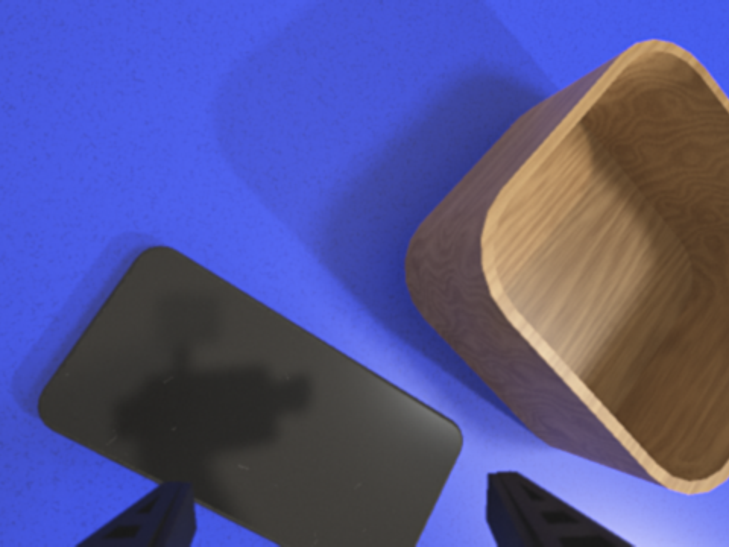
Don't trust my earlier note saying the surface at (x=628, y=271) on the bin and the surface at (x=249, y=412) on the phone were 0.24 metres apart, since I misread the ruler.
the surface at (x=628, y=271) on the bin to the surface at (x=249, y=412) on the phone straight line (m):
0.21
